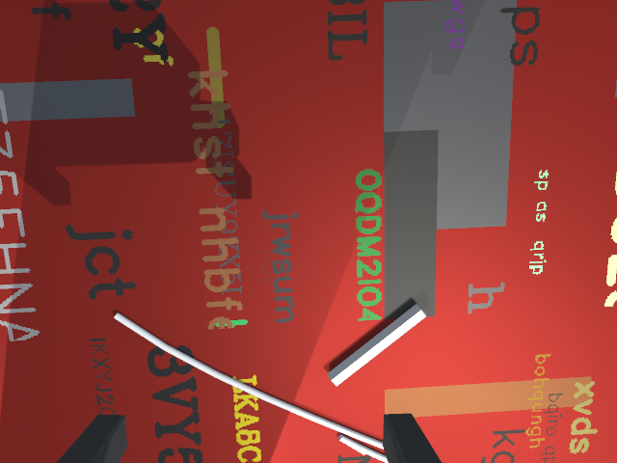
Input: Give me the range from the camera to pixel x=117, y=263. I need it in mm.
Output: 237 mm.
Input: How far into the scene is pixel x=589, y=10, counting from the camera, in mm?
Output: 234 mm.
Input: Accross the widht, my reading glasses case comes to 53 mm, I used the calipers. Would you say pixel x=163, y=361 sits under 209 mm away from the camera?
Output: No.
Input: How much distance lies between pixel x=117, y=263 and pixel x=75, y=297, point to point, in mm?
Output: 28 mm.
